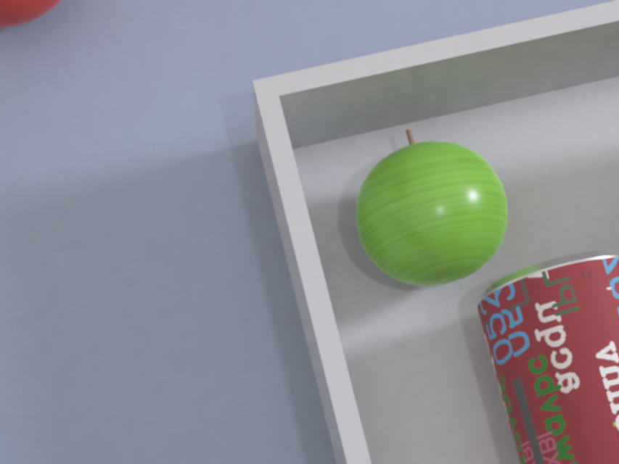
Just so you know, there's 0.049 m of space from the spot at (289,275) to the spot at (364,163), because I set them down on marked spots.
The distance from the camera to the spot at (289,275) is 0.569 m.
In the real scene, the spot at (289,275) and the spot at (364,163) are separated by 0.049 m, point to point.
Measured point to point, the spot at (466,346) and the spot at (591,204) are 0.069 m apart.
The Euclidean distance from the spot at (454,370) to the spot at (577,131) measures 0.099 m.
